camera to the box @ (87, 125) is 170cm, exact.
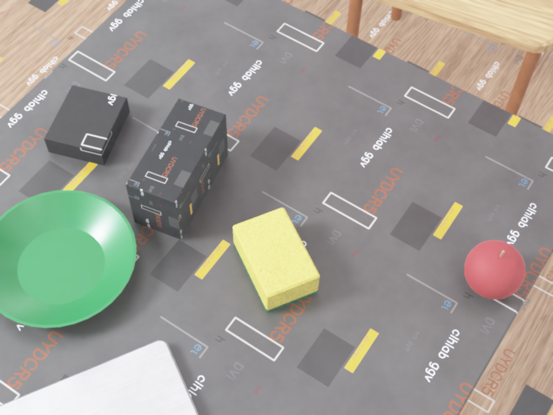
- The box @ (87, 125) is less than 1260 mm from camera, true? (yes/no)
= no
